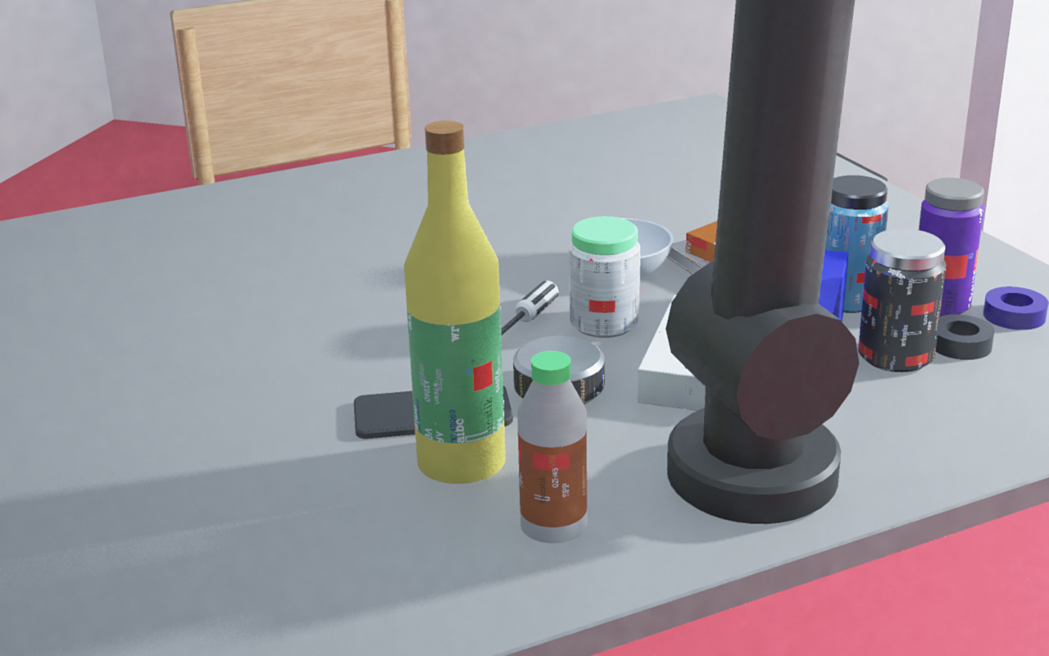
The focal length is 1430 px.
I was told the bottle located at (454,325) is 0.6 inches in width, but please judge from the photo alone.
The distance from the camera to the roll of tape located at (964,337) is 54 inches.
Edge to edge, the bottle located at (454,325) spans 2.9 inches.
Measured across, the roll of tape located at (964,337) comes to 2 inches.
